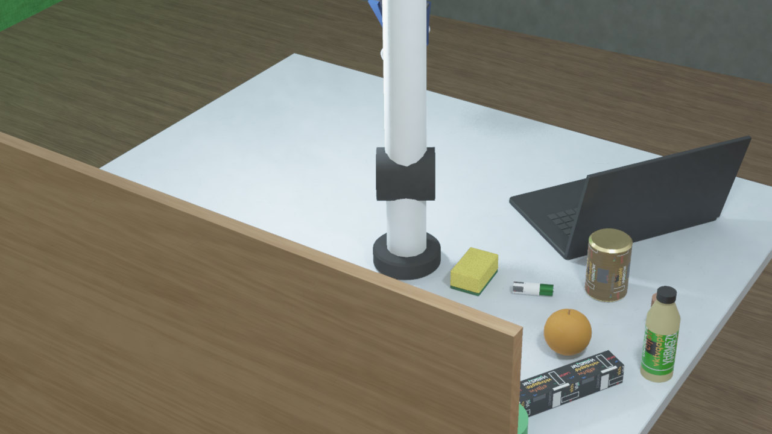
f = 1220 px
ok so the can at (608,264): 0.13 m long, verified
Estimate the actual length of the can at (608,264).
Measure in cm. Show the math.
Physical size: about 13.0 cm, as given
Answer: 13.0 cm
